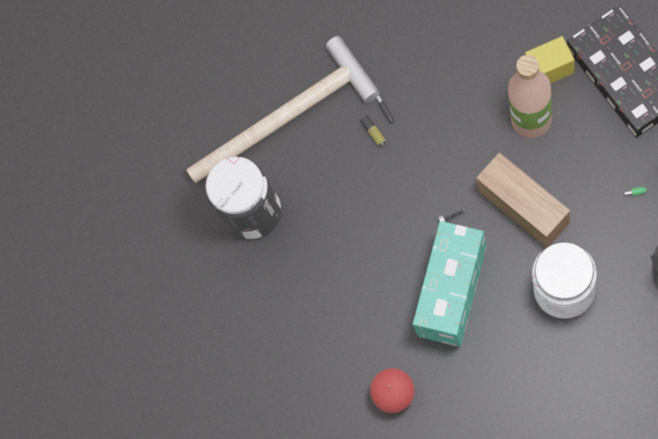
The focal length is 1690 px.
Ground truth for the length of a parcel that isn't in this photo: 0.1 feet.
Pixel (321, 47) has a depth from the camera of 8.5 feet.
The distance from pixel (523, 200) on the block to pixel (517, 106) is 0.4 feet.
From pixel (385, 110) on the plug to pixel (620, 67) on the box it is 1.2 feet.
